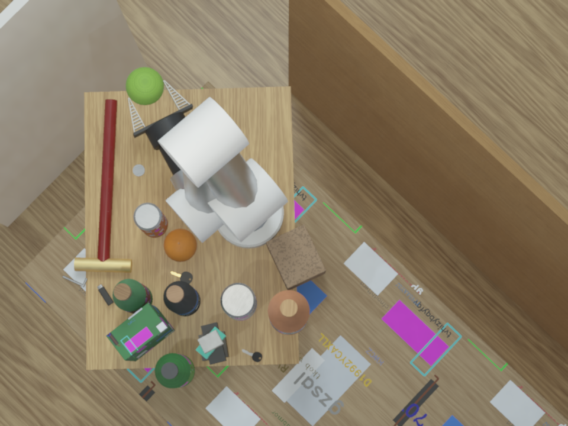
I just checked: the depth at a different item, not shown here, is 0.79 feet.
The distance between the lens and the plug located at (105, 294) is 8 feet.
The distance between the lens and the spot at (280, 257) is 7.8 feet.
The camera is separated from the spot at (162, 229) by 7.9 feet.
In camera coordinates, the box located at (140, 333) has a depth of 7.4 feet.
